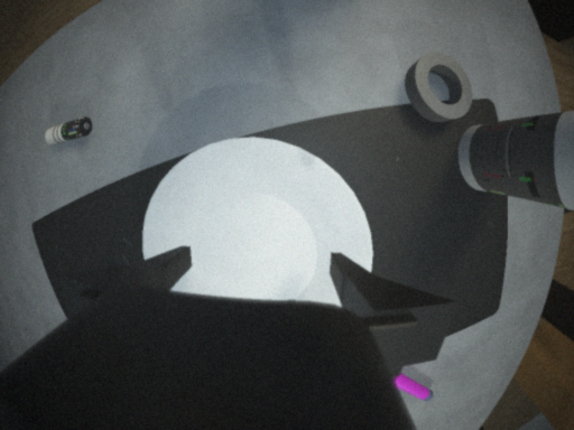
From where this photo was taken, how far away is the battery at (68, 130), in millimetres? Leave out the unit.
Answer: 153
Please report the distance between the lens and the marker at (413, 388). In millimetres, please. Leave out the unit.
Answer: 193
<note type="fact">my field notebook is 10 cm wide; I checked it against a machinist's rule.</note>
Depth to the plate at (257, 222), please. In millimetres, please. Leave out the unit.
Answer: 175
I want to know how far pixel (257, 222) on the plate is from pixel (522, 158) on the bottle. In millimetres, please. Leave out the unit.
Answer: 183
